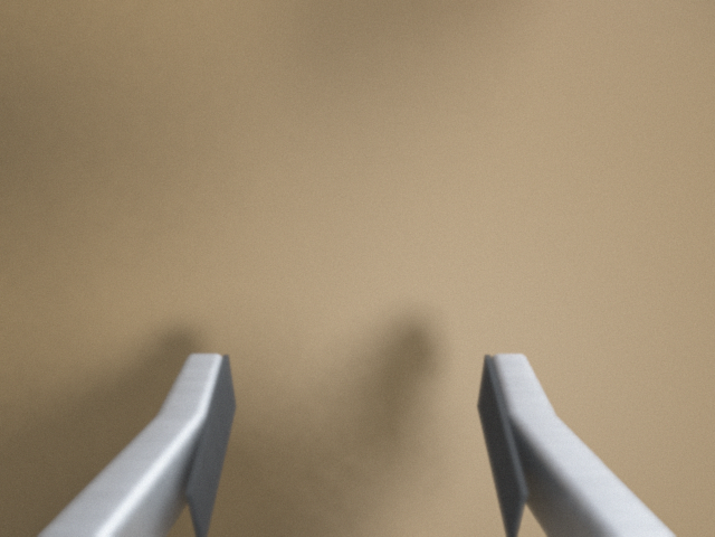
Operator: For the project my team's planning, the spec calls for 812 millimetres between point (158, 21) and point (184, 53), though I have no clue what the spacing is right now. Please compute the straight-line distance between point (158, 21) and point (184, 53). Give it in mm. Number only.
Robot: 9
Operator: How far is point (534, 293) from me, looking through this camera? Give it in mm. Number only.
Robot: 155
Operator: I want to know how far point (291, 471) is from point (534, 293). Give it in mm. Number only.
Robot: 74
